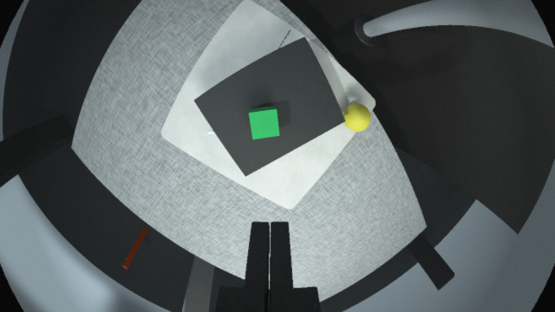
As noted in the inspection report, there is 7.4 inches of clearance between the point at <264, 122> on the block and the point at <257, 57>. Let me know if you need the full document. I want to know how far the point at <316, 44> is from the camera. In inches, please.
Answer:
~14.9 inches
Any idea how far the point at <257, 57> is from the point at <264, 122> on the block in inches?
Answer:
7.4 inches
